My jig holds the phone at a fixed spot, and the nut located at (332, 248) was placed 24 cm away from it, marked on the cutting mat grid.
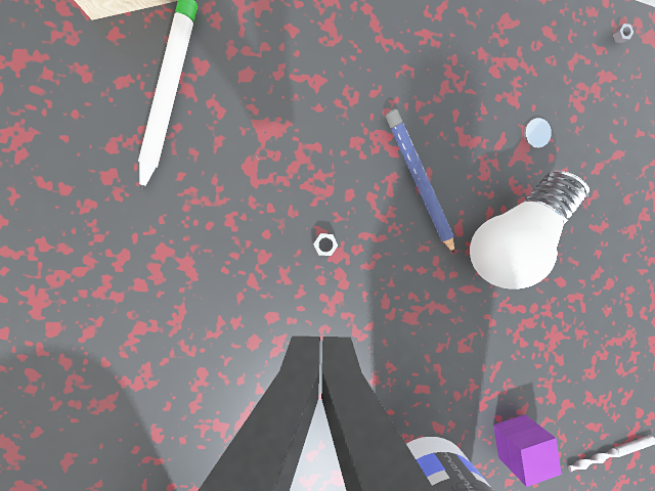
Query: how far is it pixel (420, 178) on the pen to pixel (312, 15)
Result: about 14.3 cm
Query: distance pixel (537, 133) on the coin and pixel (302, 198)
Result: about 20.5 cm
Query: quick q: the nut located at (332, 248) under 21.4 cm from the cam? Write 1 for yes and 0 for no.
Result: 0
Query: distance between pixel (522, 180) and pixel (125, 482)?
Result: about 38.9 cm
